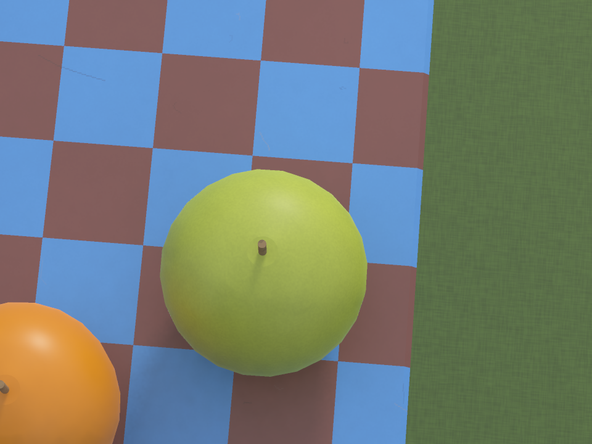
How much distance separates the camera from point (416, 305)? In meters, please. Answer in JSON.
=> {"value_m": 1.509}
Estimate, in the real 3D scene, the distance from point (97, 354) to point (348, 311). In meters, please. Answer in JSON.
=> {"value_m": 0.077}
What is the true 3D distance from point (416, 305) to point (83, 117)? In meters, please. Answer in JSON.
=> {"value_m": 0.896}
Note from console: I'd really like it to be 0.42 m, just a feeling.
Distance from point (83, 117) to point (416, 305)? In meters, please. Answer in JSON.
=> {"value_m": 0.896}
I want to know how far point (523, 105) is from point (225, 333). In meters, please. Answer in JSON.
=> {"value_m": 1.01}
